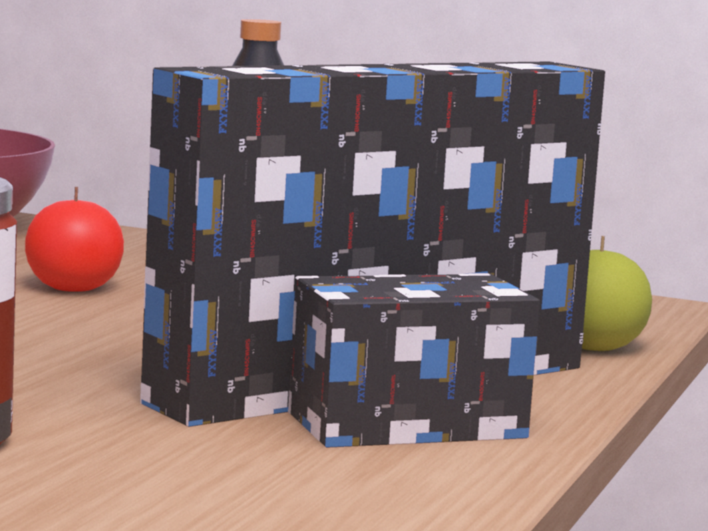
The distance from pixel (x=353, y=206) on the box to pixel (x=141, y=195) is 91 cm.
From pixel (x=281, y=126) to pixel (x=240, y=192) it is 4.3 cm.
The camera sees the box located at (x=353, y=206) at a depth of 105.8 cm.
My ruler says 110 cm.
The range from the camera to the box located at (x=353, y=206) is 110 cm.
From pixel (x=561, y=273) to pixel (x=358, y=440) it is 23.7 cm.
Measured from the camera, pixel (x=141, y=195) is 201.7 cm away.
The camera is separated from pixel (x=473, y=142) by 114.7 cm.
